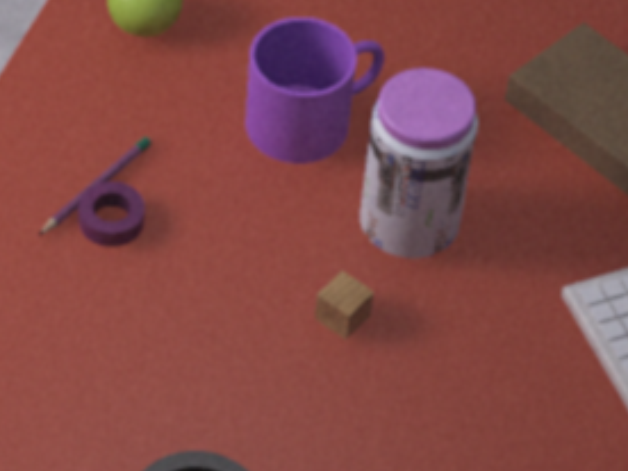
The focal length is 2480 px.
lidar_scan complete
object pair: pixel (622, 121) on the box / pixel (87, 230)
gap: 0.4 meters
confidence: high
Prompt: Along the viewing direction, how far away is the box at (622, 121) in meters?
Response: 1.83

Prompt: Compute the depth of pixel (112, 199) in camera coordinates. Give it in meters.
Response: 1.78

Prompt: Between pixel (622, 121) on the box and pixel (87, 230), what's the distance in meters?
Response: 0.4

